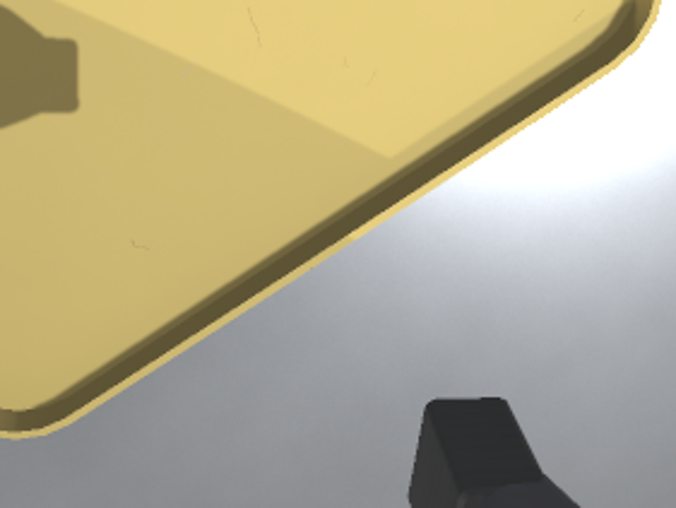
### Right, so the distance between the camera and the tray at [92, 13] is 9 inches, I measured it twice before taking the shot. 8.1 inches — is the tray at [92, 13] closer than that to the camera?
No

